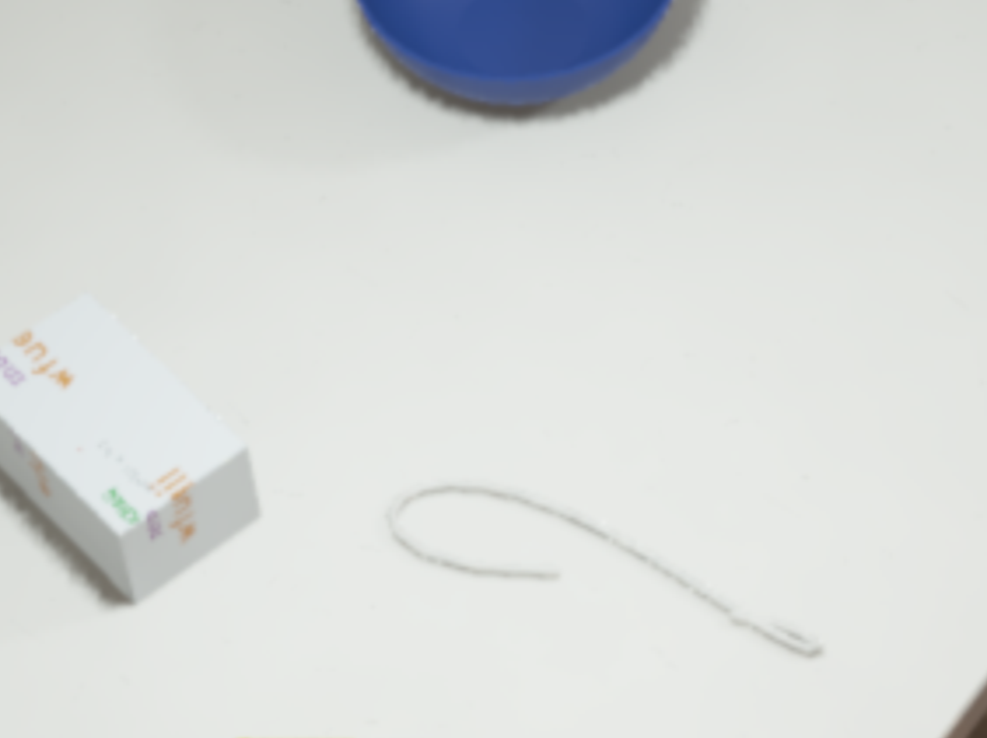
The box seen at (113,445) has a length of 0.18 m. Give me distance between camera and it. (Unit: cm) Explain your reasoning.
Actual span ≈ 18.0 cm (from the question)
Endpoints: (11, 340), (213, 548)
Apparent span = √((213 - 11)² + (548 - 340)²) = 290 px
Focal length ≈ 3680 px
Distance = focal length × actual span / apparent span = 3680 × 18.0 / 290 = 228.4 cm
